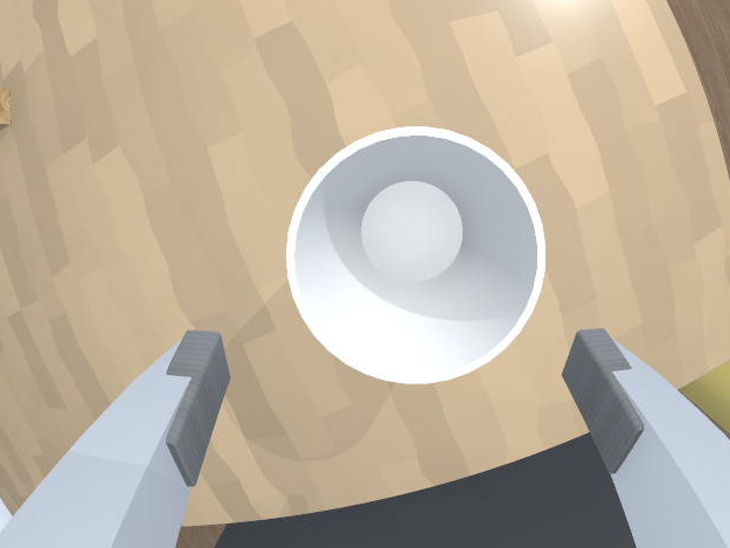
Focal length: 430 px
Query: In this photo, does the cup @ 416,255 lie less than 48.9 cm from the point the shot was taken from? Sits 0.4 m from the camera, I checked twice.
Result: Yep.
